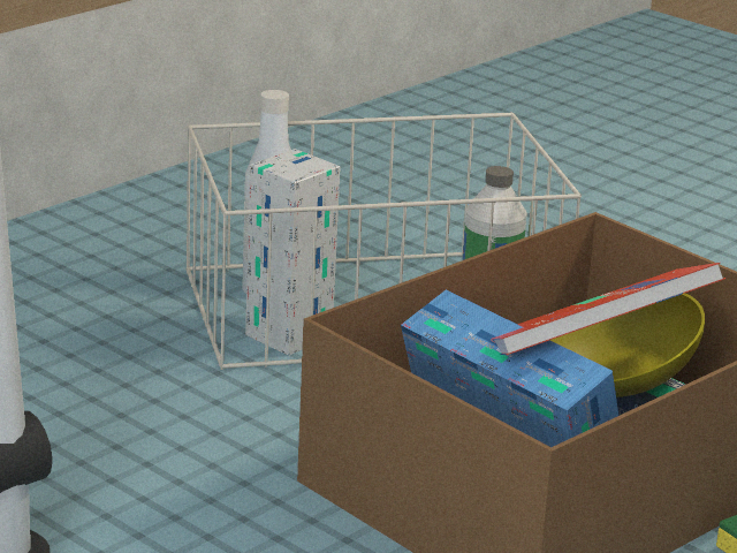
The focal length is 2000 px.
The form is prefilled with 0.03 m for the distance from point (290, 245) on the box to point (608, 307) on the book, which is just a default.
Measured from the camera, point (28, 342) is 2.09 m away.
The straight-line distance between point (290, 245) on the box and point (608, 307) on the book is 0.4 m.
